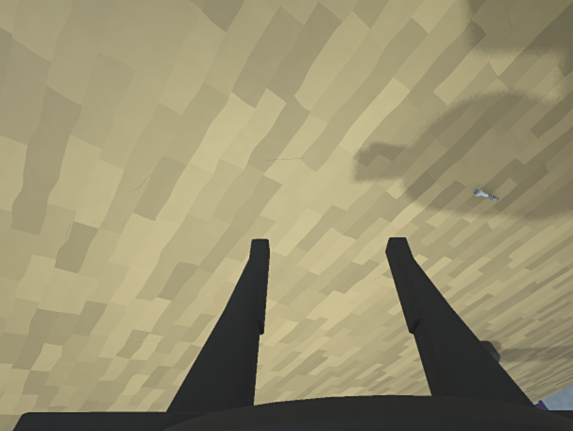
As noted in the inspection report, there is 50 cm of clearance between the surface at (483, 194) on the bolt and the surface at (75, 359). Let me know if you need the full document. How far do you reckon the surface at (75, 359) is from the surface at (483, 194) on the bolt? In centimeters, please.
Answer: 50 cm
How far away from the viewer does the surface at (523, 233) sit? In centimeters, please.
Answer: ~37.5 cm
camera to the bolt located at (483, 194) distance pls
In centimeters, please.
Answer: ~30.8 cm
